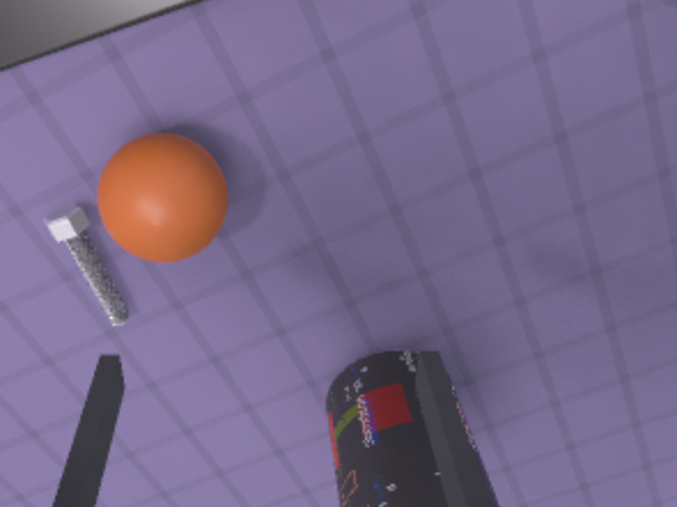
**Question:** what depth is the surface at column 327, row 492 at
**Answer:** approx. 31.2 cm

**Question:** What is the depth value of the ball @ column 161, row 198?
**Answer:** approx. 18.9 cm

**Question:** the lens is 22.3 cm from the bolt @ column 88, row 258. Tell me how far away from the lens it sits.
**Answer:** 22.3 cm

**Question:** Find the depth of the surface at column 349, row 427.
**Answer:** approx. 23.9 cm

